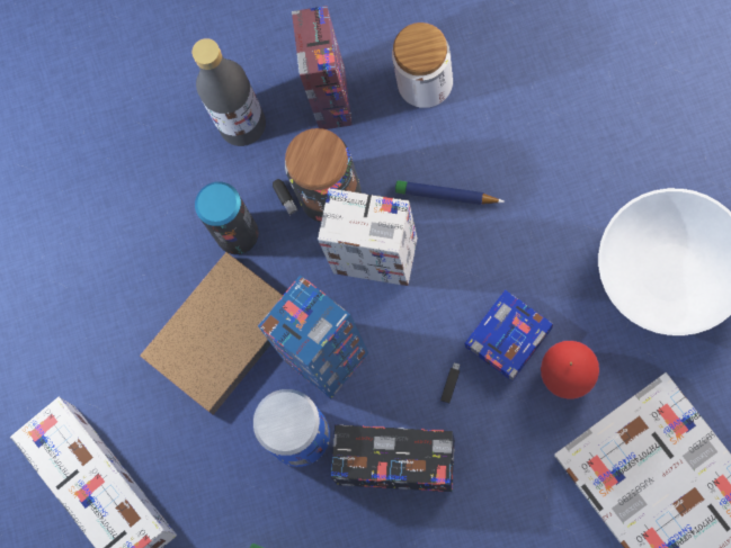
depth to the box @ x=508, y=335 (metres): 1.74
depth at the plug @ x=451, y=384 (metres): 1.75
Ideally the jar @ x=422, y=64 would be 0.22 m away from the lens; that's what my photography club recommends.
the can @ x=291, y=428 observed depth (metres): 1.65
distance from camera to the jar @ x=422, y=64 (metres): 1.74
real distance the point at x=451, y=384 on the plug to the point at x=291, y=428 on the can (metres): 0.21
